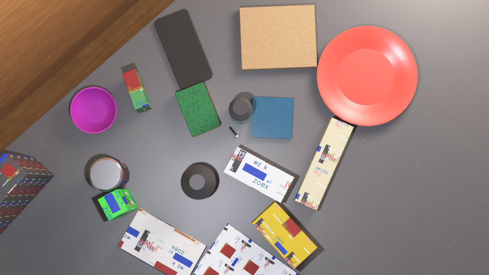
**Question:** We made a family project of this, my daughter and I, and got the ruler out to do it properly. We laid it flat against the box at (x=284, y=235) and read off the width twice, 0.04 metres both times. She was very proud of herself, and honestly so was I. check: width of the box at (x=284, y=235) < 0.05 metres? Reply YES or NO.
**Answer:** YES.

